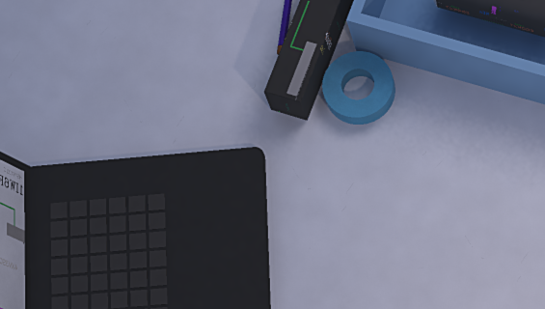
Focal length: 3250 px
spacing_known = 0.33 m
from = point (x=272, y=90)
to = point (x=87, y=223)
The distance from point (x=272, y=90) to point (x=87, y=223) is 0.33 m.
